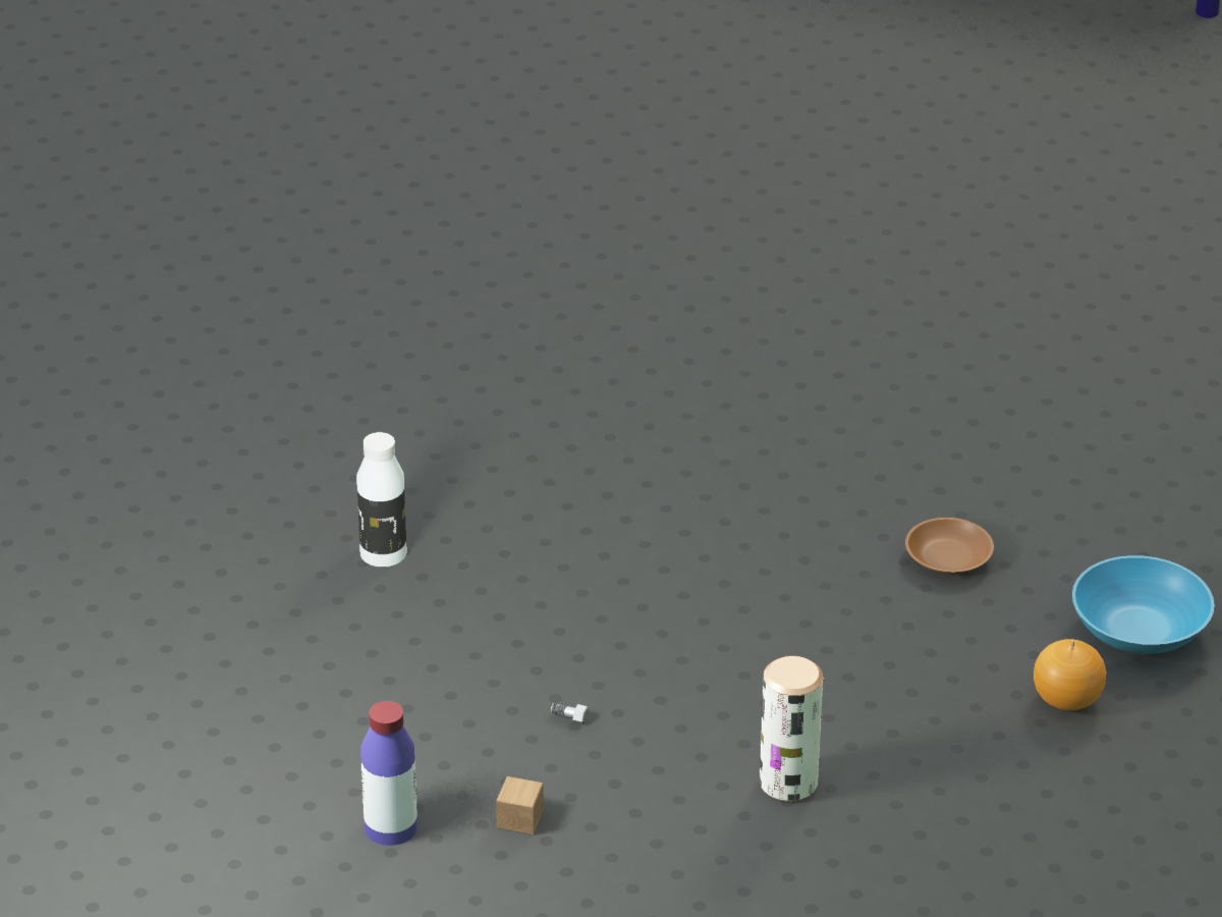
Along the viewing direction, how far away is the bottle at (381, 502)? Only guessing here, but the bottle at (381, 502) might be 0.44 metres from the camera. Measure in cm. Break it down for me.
Physical size ≈ 4.5 cm
Opposite edges: (357, 500), (404, 498)
Apparent size = √((404 - 357)² + (500 - 498)²) = 47 px
Focal length ≈ 3700 px
Depth = focal length · physical size / apparent size = 3700 · 4.5 / 47 = 354.3 cm
